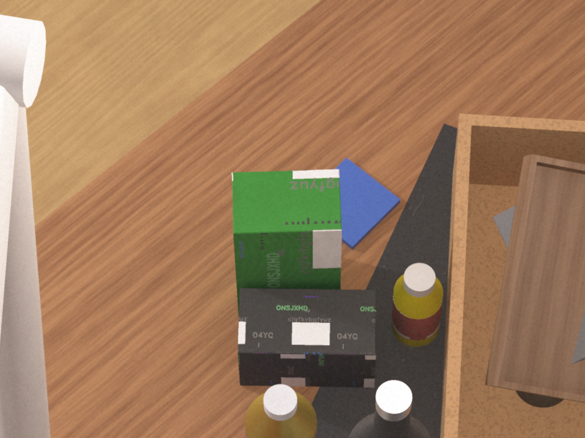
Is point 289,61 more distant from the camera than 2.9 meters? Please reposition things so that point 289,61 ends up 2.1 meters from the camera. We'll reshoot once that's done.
no
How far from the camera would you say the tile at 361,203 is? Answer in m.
around 2.4 meters
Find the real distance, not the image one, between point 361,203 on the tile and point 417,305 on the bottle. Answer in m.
around 0.2 meters
